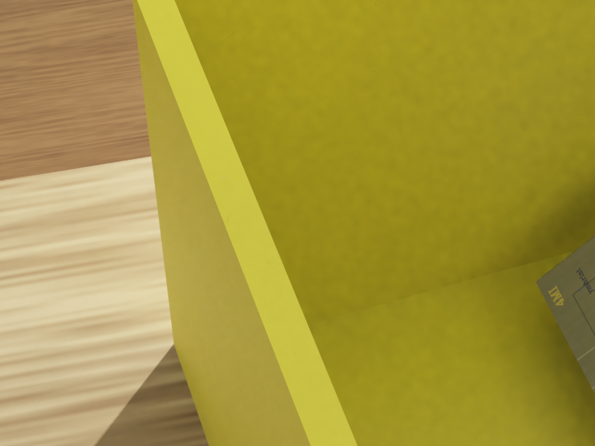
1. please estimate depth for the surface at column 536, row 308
About 569 millimeters.
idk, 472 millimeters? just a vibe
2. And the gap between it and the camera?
About 569 millimeters.
